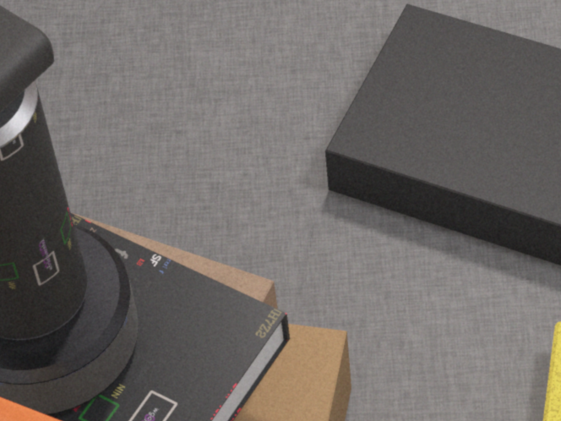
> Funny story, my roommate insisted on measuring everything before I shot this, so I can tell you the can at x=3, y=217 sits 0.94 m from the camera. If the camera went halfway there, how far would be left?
0.47 m.
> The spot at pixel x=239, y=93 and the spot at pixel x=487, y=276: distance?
0.223 m.
